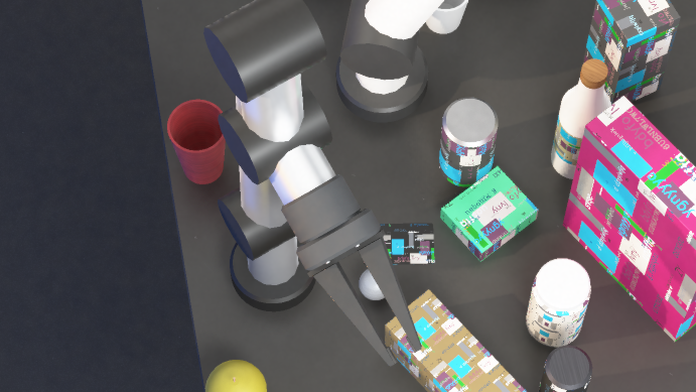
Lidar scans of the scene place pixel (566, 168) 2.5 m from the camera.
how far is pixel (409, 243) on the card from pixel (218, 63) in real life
0.63 m
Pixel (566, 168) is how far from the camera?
2.5 m
